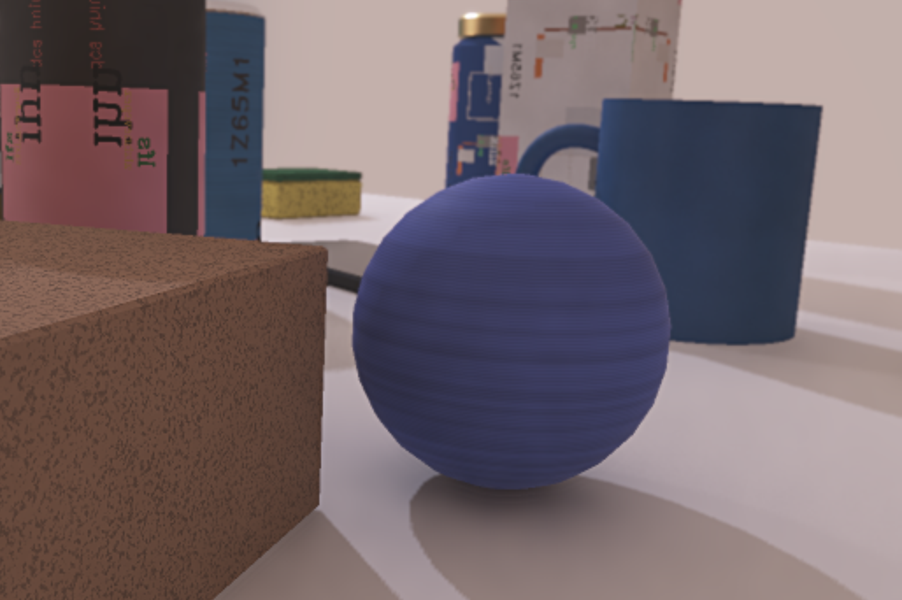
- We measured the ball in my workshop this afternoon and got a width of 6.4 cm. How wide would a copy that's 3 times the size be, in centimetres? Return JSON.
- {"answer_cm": 19.2}
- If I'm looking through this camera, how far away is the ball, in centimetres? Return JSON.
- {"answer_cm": 20.7}
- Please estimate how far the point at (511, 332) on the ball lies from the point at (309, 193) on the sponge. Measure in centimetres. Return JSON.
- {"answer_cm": 62.4}
